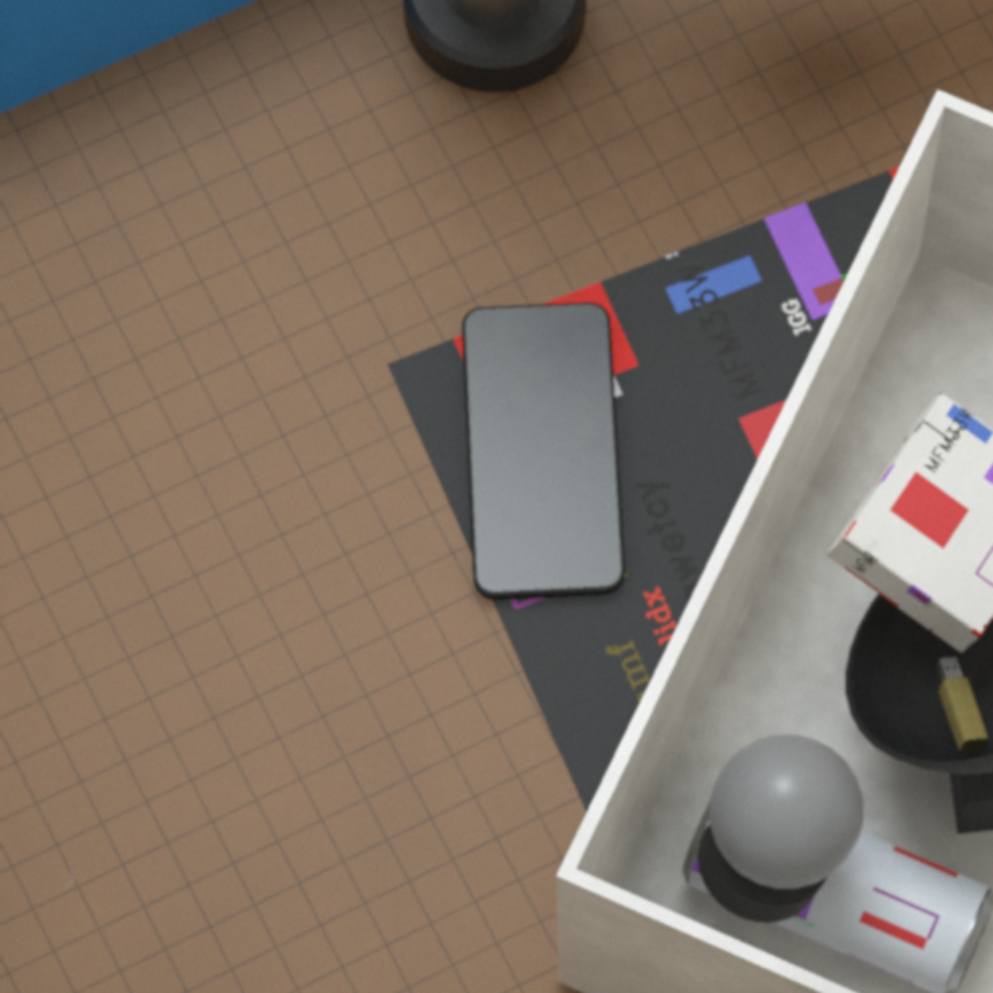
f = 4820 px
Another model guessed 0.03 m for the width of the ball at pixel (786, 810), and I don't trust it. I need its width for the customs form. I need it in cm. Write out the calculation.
Distance: about 206.8 cm
Opposite edges: (711, 811), (862, 811)
Apparent span = 862 - 711 = 151 px
Actual span = distance * apparent span / focal length = 206.8 * 151 / 4820 = 6.5 cm
